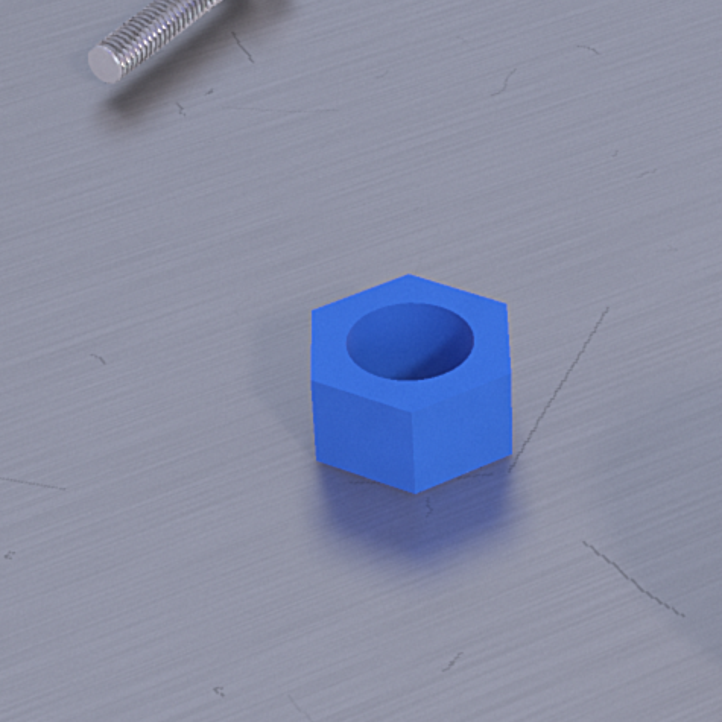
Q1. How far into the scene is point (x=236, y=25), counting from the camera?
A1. Estimated at 698 mm.

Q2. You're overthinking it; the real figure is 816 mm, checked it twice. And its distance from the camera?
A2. No need to estimate: it's 816 mm.

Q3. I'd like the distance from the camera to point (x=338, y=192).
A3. The camera is 749 mm from point (x=338, y=192).

